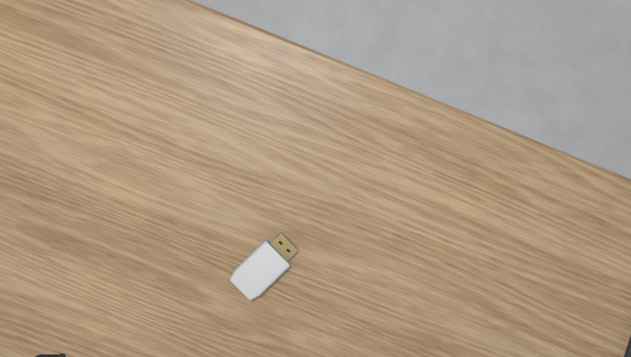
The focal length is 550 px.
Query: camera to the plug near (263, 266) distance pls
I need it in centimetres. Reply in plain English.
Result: About 30.7 cm from the camera.
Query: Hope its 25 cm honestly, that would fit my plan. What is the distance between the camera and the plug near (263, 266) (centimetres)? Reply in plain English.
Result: It's about 30.7 cm away.
